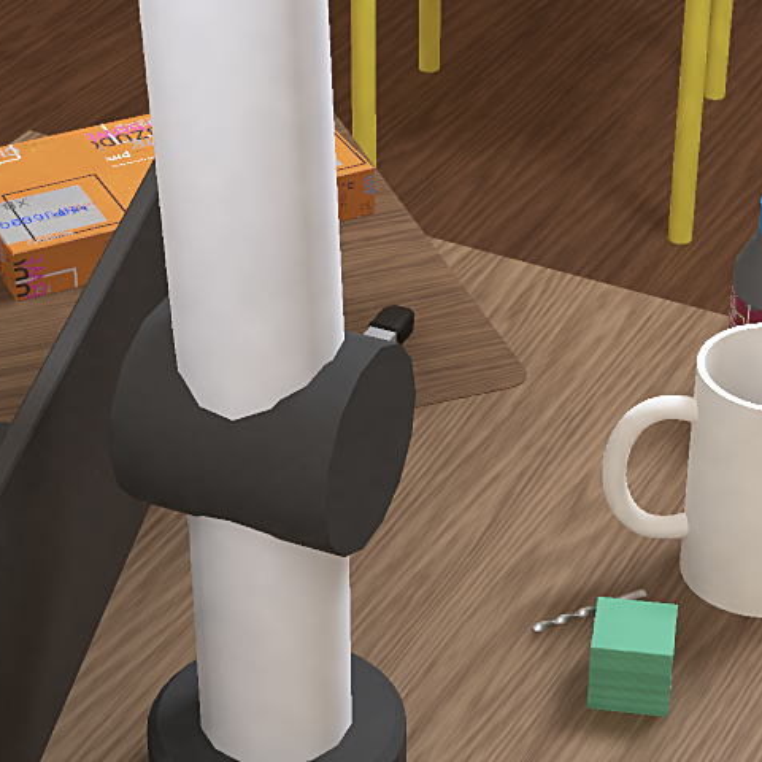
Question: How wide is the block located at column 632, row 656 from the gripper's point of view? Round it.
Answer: 3 centimetres

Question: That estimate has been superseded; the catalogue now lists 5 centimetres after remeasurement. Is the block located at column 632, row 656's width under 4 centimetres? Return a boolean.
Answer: false

